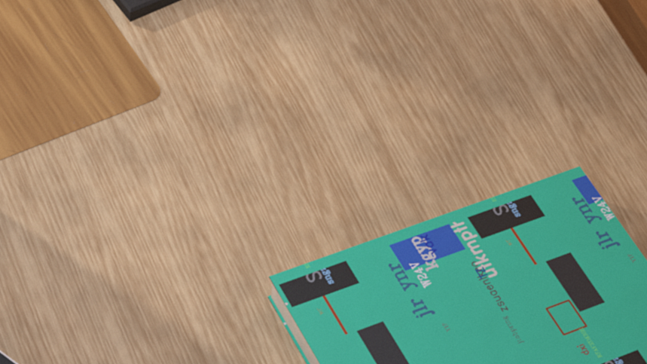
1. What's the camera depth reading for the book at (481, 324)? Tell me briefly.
155 centimeters from the camera.
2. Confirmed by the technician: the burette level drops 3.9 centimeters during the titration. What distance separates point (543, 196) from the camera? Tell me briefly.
162 centimeters from the camera.
